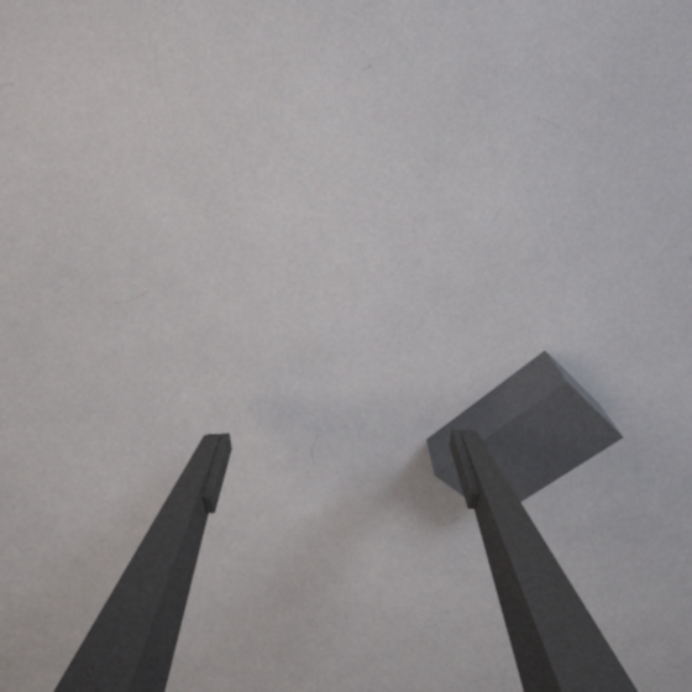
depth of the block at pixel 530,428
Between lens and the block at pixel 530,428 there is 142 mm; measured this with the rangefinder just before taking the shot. 142 mm
